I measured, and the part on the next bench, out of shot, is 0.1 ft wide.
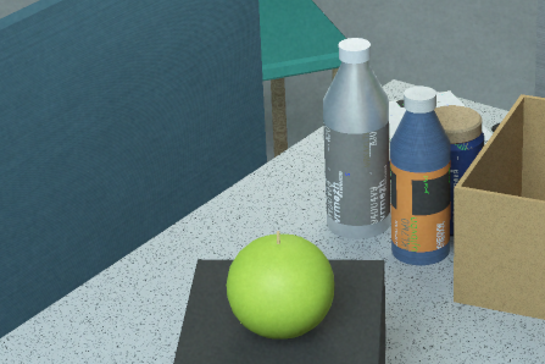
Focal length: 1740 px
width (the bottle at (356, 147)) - 0.2 ft
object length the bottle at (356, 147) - 0.7 ft
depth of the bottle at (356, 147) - 5.4 ft
